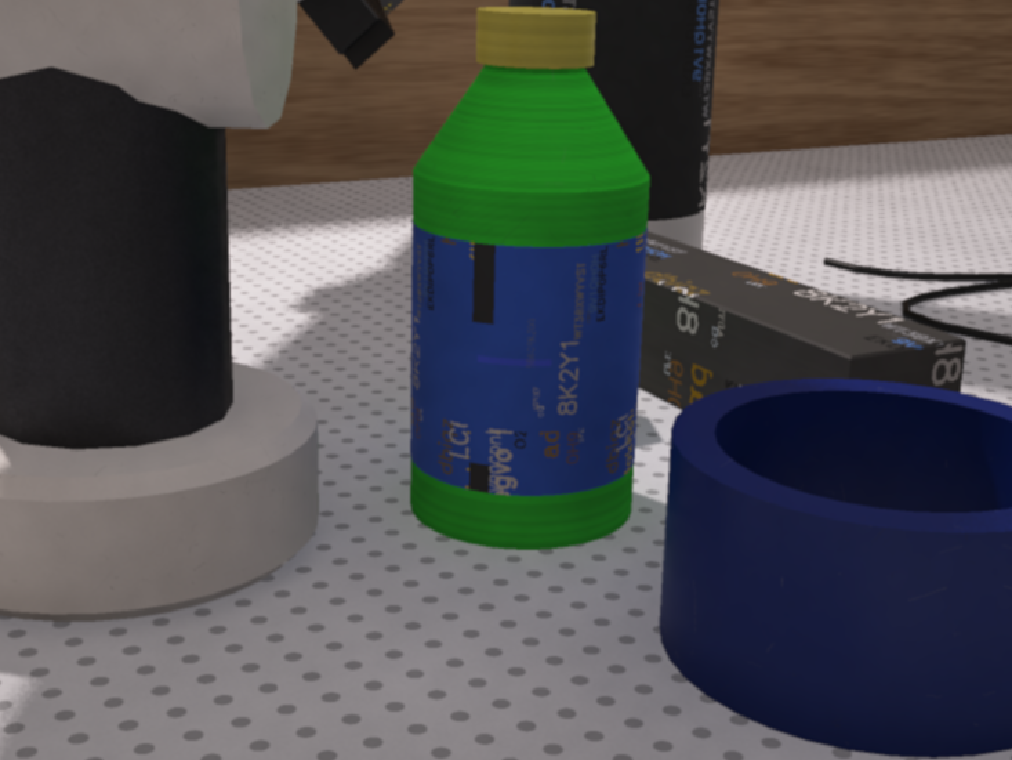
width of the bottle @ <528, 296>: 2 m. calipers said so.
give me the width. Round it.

About 2 inches, going by the photo. Is 2 m a typo?

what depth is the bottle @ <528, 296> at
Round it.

14 inches.

